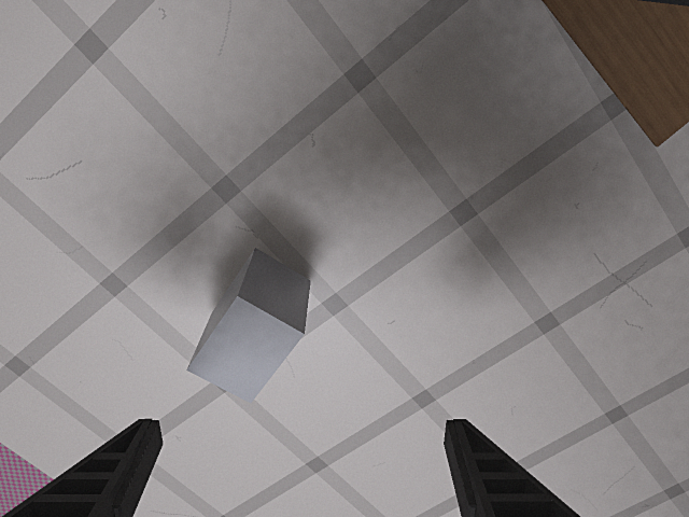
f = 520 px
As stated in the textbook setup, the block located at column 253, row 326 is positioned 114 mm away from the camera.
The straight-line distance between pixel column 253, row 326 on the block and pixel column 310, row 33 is 65 mm.
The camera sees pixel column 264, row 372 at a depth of 119 mm.
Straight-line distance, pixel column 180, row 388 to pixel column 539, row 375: 105 mm.
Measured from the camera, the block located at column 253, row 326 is 114 mm away.
